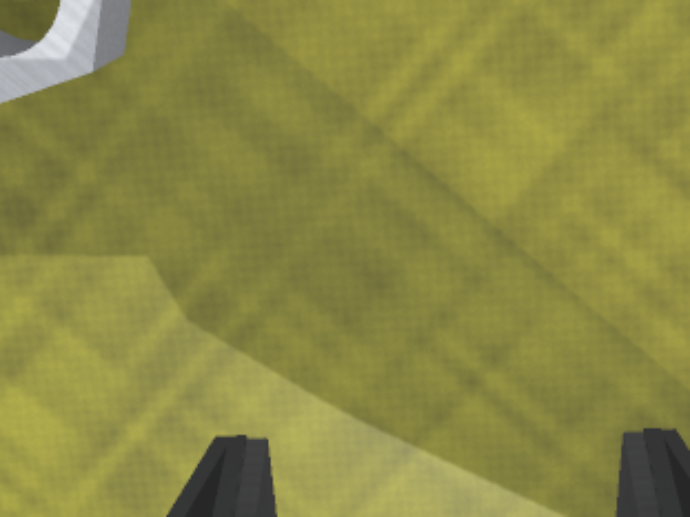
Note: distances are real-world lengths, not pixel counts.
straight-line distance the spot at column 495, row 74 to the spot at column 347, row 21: 0.025 m.
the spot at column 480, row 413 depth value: 0.218 m.
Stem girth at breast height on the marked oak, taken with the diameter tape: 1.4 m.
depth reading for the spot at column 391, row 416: 0.22 m.
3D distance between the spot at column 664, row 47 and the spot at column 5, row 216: 0.11 m.
